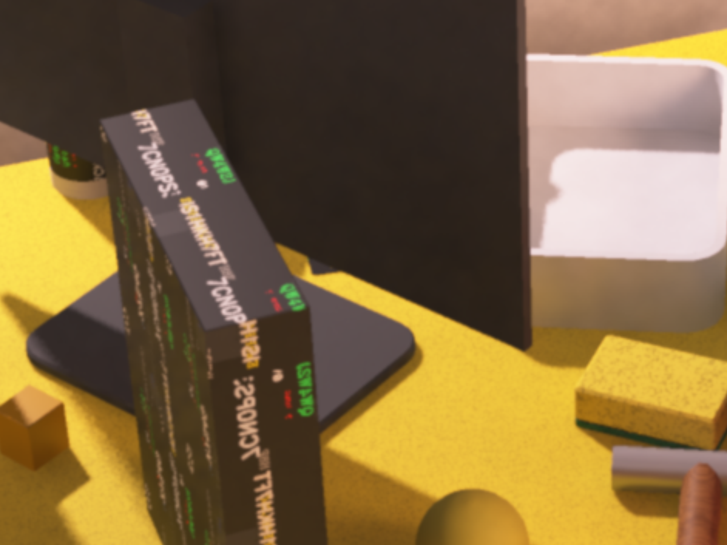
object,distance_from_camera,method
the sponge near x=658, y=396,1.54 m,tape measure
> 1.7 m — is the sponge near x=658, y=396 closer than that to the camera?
yes
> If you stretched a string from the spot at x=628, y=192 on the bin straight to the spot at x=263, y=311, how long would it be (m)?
0.53 m
